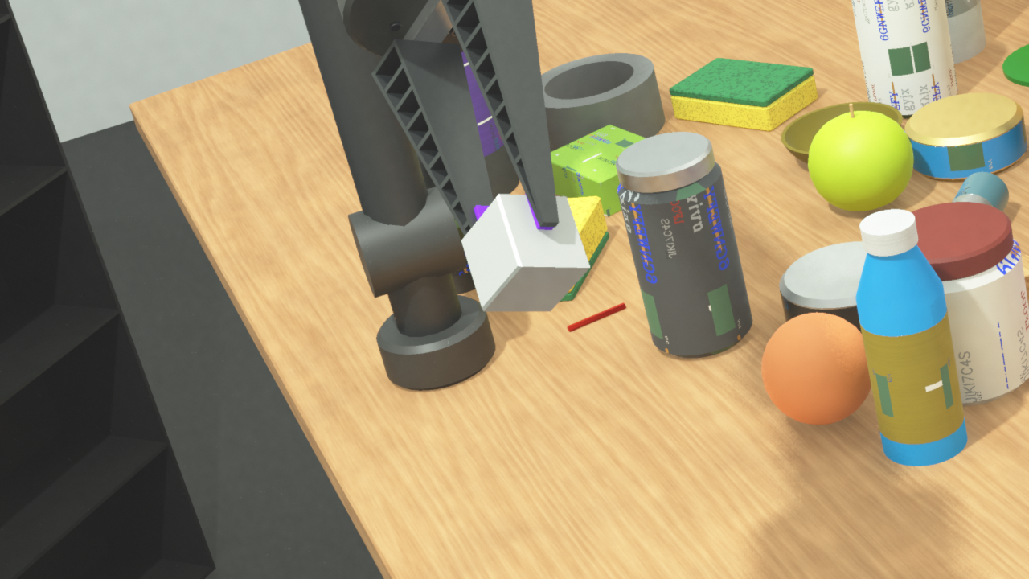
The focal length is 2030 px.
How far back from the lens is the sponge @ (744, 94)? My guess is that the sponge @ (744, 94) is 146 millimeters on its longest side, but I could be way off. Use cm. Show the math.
Real size ≈ 11.7 cm
Endpoints: (671, 86), (813, 102)
Size in pixels = √((813 - 671)² + (102 - 86)²) = 143 px
Depth = focal length × real size / size in pixels = 2030 × 11.7 / 143 = 166.1 cm
